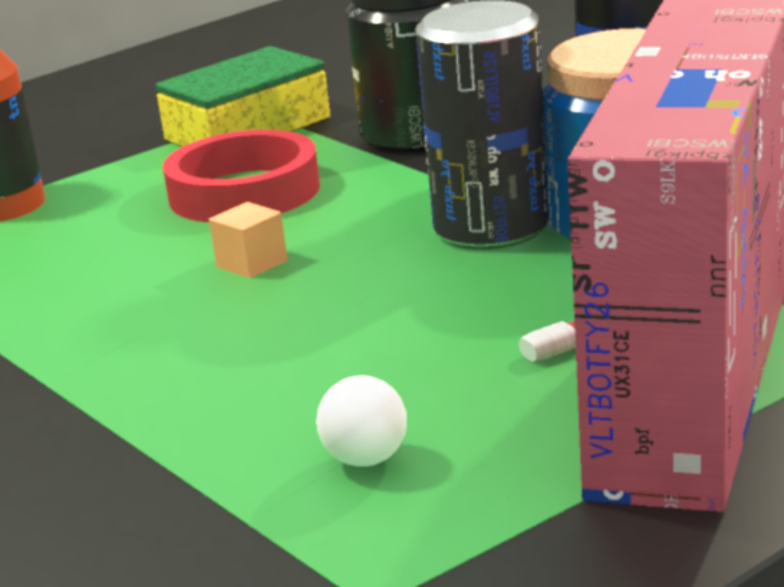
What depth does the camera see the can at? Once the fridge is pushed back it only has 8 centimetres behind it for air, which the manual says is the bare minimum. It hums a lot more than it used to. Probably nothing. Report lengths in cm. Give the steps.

Physical size ≈ 6.5 cm
Edges: (424, 128), (543, 122)
Apparent size = √((543 - 424)² + (128 - 122)²) = 119 px
Focal length ≈ 1700 px
Depth = focal length × physical size / apparent size = 1700 × 6.5 / 119 = 92.9 cm
